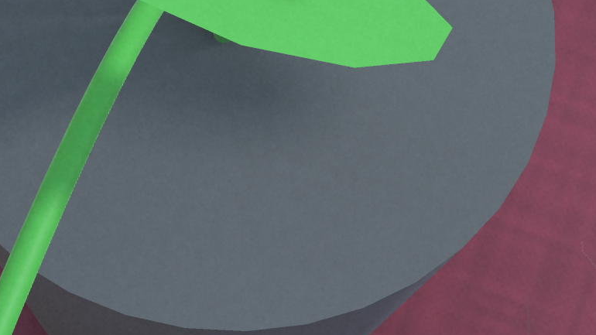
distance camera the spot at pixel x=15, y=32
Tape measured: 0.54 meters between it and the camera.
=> 0.54 meters
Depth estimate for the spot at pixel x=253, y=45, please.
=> 0.332 meters
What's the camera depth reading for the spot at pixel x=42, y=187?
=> 0.356 meters
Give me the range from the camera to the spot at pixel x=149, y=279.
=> 0.517 meters
